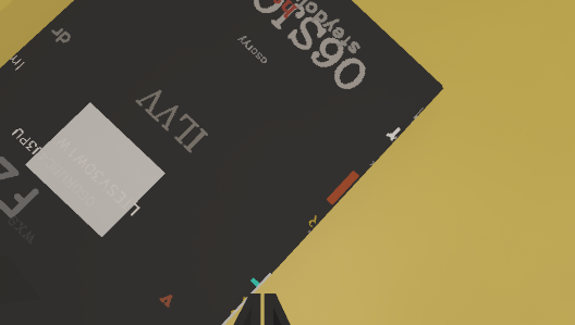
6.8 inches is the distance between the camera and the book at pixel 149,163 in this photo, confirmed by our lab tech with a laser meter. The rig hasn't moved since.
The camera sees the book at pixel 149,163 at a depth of 6.8 inches.
